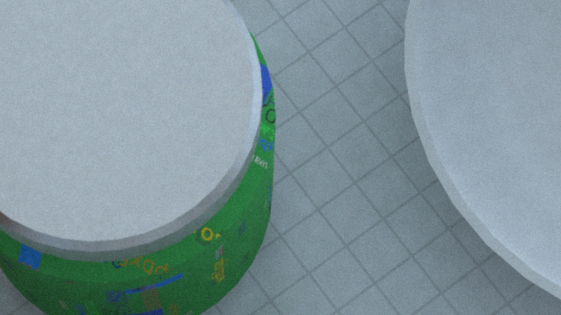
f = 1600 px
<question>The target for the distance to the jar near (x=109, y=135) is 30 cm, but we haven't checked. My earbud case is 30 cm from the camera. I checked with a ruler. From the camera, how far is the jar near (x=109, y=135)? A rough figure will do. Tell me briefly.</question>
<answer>It's about 37 cm away.</answer>
